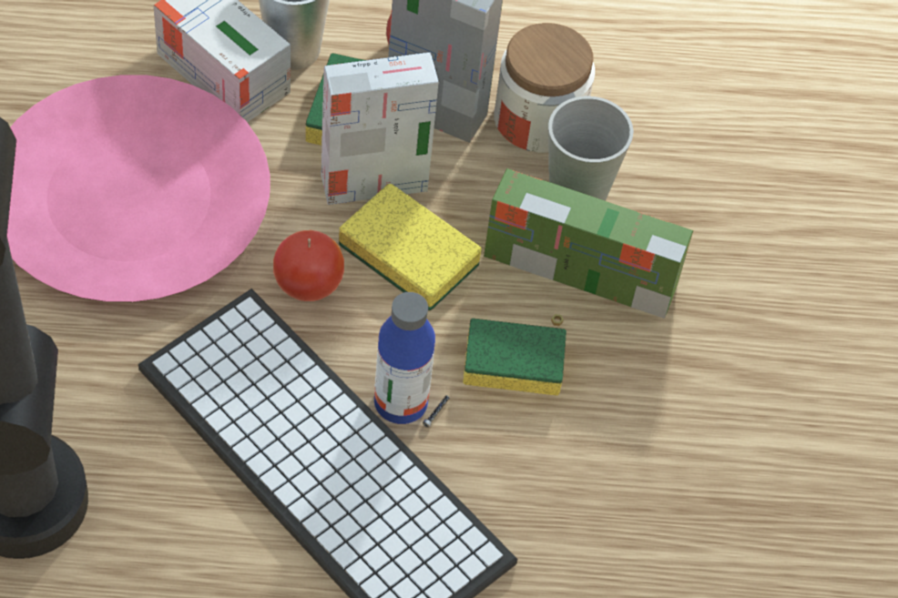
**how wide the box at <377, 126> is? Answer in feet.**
0.3 ft

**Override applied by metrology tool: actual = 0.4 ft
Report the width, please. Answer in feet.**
0.4 ft

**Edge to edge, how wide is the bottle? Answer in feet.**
0.2 ft

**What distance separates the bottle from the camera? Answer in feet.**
6.5 ft

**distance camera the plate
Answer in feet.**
7.4 ft

